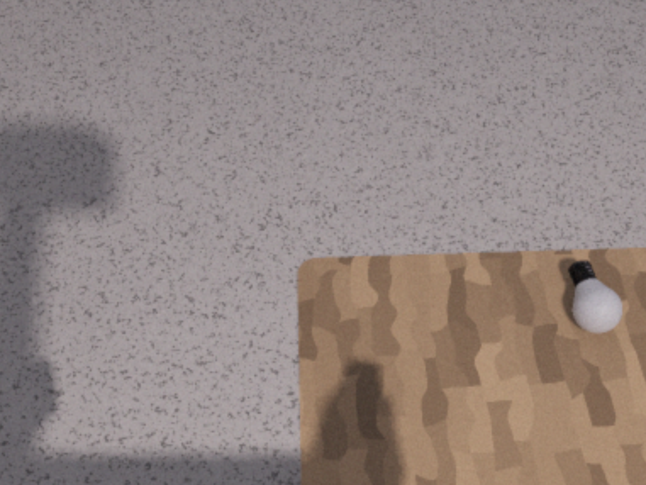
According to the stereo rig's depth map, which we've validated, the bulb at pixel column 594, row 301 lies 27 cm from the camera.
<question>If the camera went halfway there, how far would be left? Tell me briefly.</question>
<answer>It works out to 13.5 cm.</answer>
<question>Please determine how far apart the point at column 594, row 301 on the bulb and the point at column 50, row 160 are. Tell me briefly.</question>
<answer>It comes to 23.6 cm.</answer>
